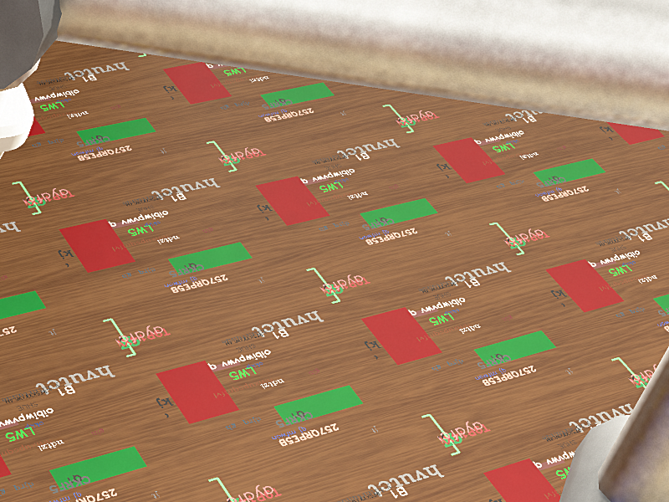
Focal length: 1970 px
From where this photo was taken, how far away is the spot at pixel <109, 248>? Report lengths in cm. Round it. 257
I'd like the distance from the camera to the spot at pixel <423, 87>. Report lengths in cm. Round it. 100
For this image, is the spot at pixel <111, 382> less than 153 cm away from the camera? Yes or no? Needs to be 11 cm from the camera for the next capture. no
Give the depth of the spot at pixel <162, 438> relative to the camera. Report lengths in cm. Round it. 231
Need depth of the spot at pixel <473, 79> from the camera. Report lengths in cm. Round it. 99
